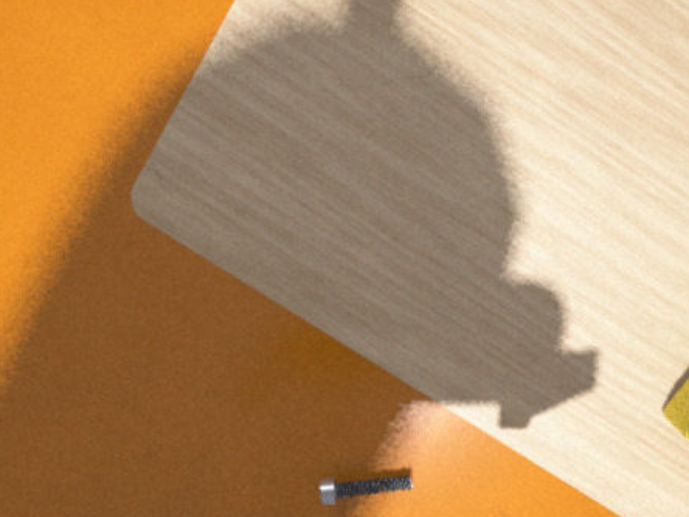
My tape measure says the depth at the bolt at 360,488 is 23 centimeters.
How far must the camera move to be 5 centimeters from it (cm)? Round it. 18 centimeters
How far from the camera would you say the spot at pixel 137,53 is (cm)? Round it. roughly 22 centimeters
